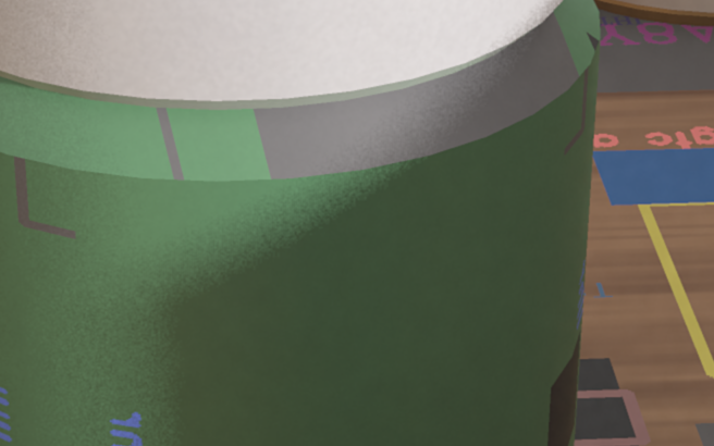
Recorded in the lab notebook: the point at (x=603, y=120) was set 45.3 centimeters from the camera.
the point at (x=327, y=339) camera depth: 24.1 centimeters
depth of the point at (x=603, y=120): 45.3 centimeters
